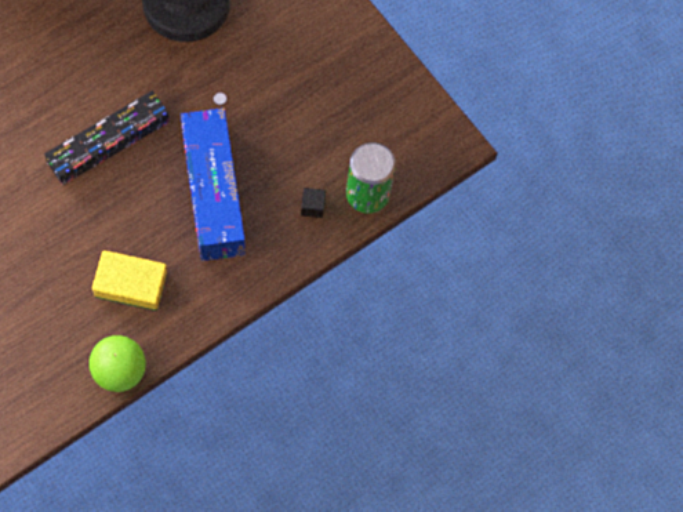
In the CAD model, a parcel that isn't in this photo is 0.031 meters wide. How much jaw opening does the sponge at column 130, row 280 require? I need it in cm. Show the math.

Depth ~ 236.4 cm
Opposite edges: (124, 302), (135, 256)
Span in the image = sqrt((135 - 124)**2 + (302 - 256)**2) = 47 px
Focal length ~ 1610 px
Physical span = depth * span in the image / focal length = 236.4 * 47 / 1610 = 6.9 cm
